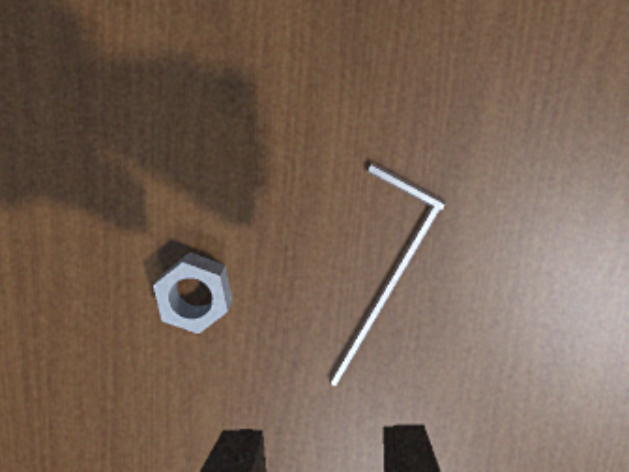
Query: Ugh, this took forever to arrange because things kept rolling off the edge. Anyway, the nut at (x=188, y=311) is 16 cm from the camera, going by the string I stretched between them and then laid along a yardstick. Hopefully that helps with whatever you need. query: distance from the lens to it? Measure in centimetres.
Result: The distance between the lens and the nut at (x=188, y=311) is 16 cm.
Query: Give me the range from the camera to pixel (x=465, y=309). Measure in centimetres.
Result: The distance from the camera to pixel (x=465, y=309) is 16.2 cm.
